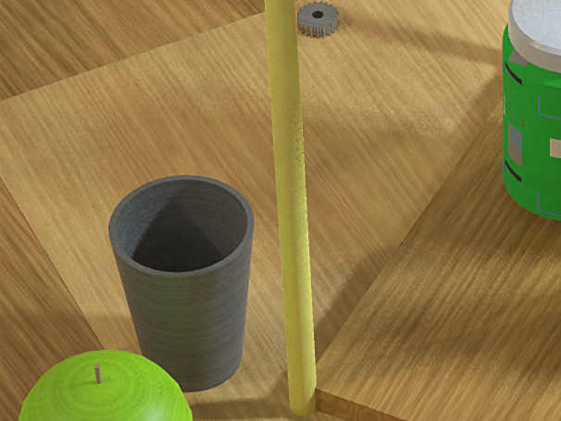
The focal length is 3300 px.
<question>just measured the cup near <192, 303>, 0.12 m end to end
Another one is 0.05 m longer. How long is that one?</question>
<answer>0.17 m</answer>
